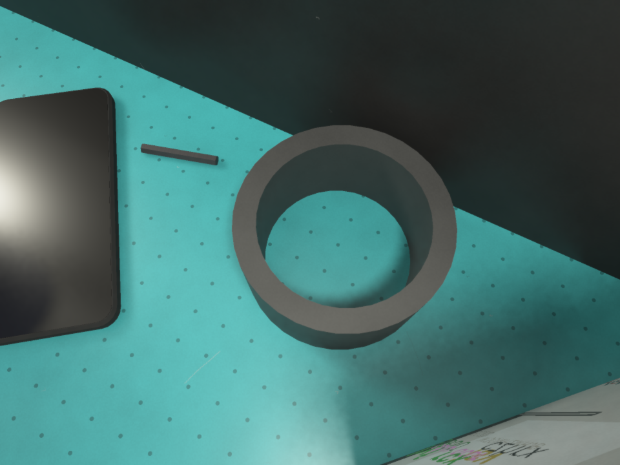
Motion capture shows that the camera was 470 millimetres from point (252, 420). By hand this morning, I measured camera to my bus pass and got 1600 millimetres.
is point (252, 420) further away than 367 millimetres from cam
yes
